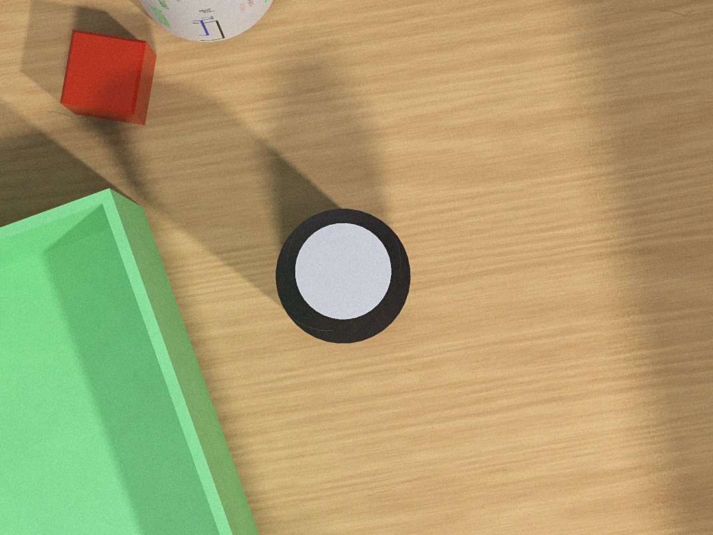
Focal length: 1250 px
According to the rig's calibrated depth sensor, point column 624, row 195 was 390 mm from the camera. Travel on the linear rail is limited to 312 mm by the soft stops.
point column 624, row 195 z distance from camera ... 390 mm
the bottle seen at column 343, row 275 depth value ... 289 mm
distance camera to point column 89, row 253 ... 385 mm
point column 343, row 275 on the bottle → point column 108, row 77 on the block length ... 120 mm
